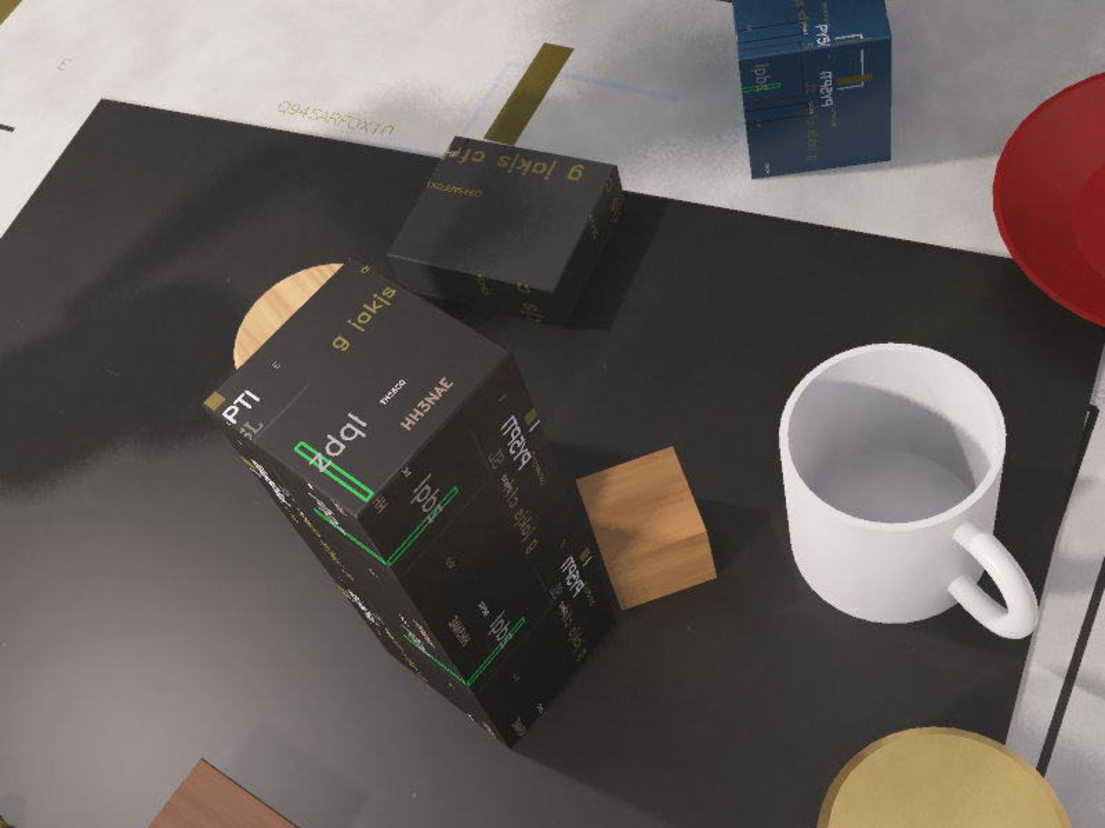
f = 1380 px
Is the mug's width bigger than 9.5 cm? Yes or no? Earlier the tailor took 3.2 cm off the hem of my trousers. no
